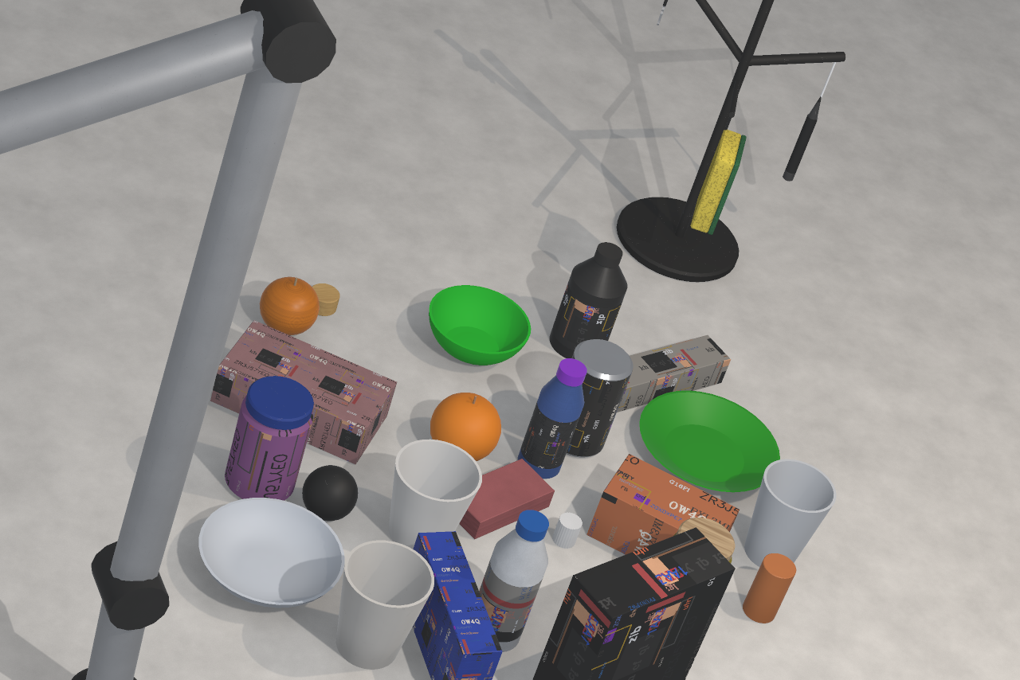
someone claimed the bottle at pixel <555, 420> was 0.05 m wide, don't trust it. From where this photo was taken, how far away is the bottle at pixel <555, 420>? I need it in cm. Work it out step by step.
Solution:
Actual size ≈ 4.8 cm
Opposite edges: (534, 409), (576, 425)
Size in the image = sqrt((576 - 534)^2 + (425 - 409)^2) = 45 px
Focal length ≈ 2320 px
Depth = focal length * actual size / size in the image = 2320 * 4.8 / 45 = 247.5 cm
